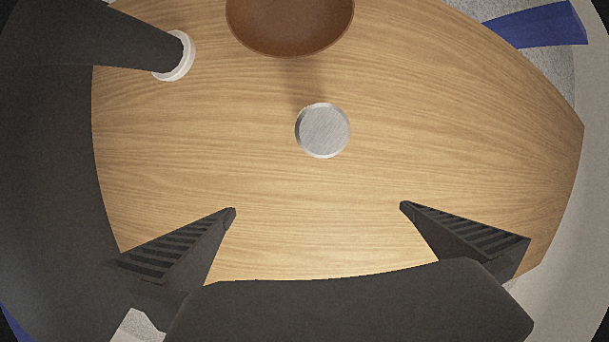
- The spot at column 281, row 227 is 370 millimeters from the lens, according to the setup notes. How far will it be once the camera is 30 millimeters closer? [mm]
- 340 millimeters
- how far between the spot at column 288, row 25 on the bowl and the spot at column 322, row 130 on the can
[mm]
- 207 millimeters
